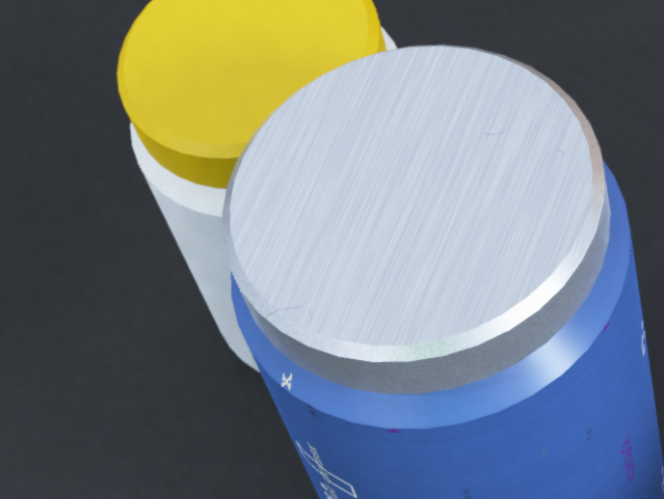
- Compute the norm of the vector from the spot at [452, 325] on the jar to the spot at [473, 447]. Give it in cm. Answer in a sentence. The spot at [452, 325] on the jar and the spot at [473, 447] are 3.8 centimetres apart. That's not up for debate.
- You said it's 3.8 cm.
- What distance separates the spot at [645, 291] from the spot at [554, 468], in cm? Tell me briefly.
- Straight line: 14.7 cm.
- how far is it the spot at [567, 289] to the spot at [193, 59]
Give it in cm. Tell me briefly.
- Straight line: 14.7 cm.
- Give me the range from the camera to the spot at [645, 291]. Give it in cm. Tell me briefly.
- 57.9 cm.
